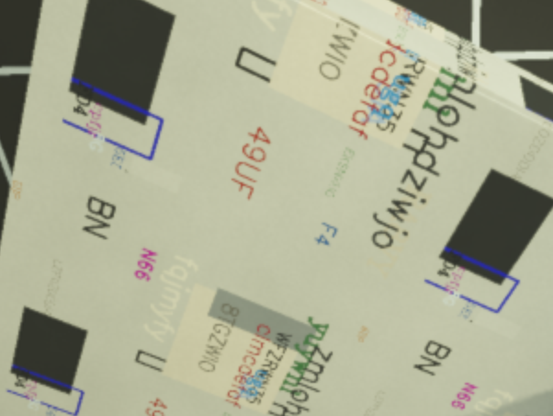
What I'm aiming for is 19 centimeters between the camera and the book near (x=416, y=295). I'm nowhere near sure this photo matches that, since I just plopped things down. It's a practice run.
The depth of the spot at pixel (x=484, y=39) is 15 centimeters.
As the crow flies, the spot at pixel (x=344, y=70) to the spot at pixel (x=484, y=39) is 3 centimeters.
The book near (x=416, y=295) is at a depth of 15 centimeters.
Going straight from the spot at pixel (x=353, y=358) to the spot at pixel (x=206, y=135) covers 6 centimeters.
